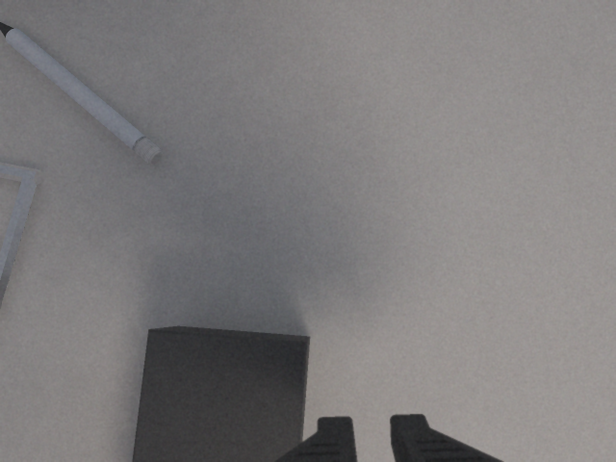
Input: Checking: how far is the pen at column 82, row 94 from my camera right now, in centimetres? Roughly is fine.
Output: 21 cm
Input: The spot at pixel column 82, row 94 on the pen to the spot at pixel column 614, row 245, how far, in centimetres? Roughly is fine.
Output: 23 cm
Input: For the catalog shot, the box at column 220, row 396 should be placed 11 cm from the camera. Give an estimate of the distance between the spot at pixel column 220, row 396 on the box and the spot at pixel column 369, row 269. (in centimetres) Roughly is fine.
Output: 8 cm
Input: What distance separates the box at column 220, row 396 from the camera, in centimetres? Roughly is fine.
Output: 16 cm
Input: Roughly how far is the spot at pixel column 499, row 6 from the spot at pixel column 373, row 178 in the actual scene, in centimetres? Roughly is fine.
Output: 9 cm
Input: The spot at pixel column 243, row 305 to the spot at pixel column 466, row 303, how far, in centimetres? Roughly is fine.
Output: 9 cm
